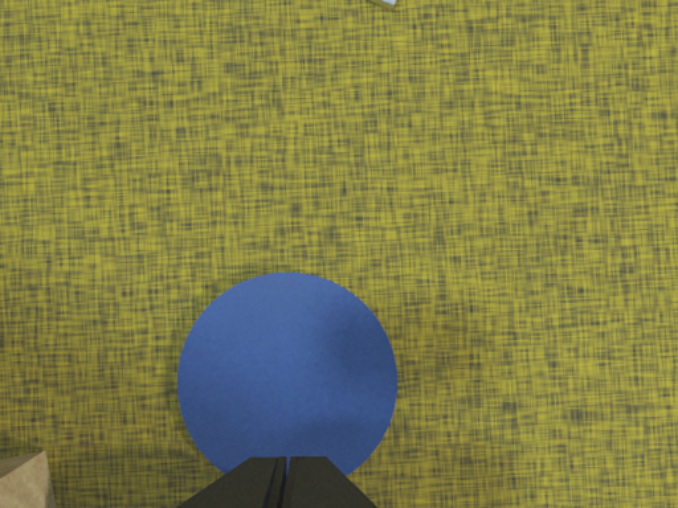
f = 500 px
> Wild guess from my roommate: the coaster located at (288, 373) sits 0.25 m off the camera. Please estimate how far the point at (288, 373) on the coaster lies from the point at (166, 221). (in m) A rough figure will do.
0.09 m
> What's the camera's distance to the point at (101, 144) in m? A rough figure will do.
0.24 m
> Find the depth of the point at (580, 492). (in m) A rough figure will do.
0.24 m
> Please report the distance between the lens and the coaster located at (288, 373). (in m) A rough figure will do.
0.23 m
